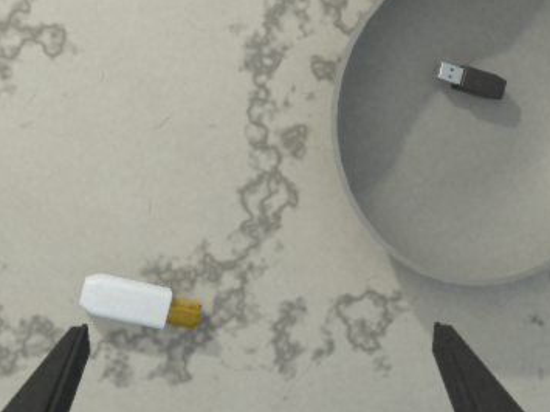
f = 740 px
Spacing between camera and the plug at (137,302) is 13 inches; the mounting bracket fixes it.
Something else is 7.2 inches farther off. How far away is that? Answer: 20.2 inches
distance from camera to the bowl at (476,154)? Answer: 14.8 inches
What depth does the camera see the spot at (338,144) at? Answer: 12.8 inches
